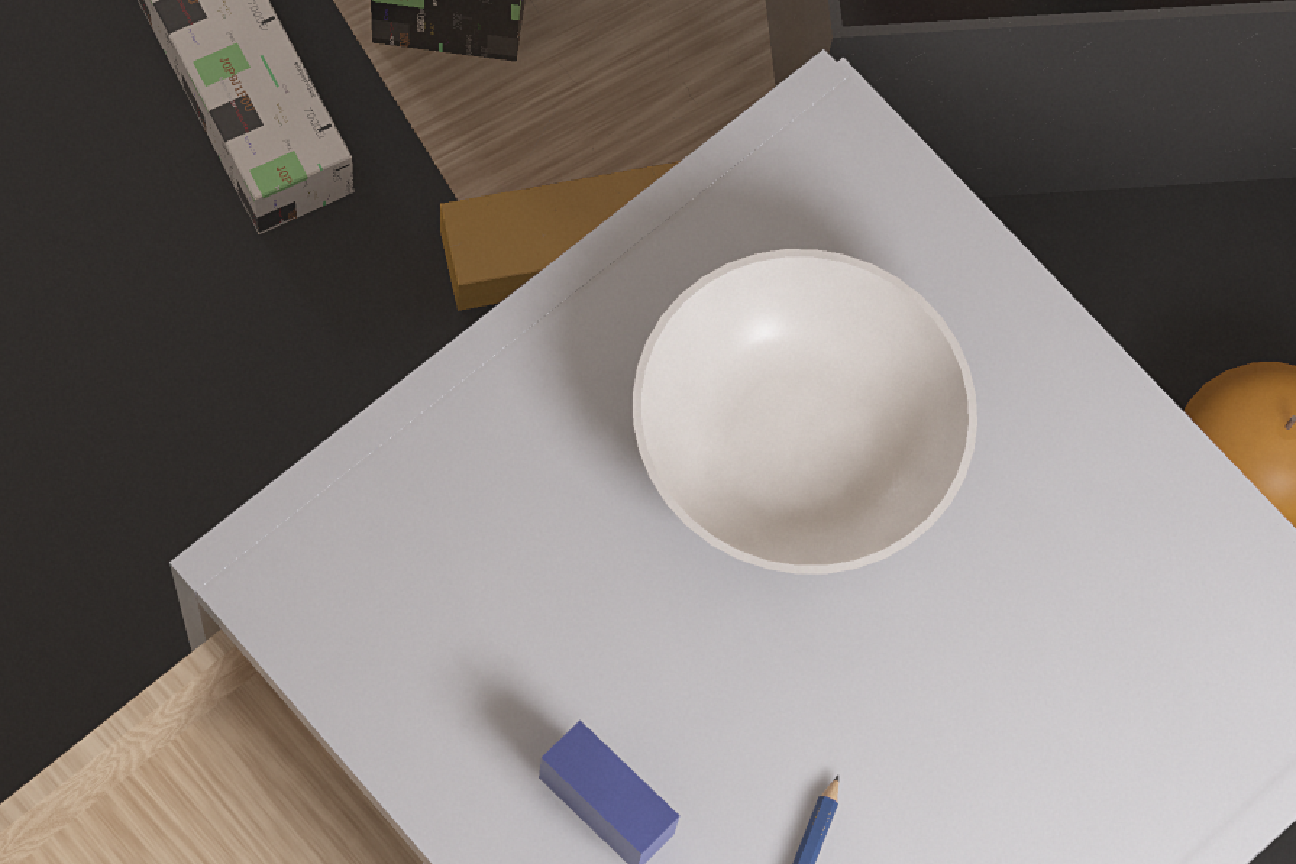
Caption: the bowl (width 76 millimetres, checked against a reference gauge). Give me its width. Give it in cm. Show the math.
Actual size ≈ 7.6 cm, as given
Answer: 7.6 cm
